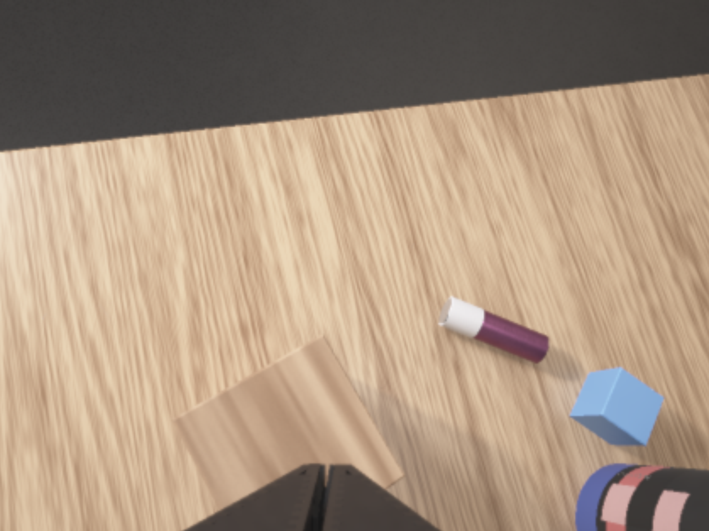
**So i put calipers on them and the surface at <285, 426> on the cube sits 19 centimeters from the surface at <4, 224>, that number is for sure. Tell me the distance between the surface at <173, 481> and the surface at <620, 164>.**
35 centimeters

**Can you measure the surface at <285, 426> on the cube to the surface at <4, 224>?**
19 centimeters

